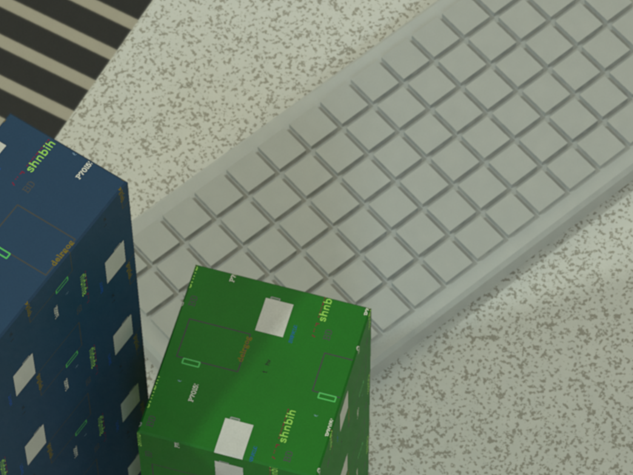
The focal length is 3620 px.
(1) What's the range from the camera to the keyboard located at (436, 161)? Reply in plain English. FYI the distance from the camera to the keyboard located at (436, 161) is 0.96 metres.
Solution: 0.96 metres from the camera.
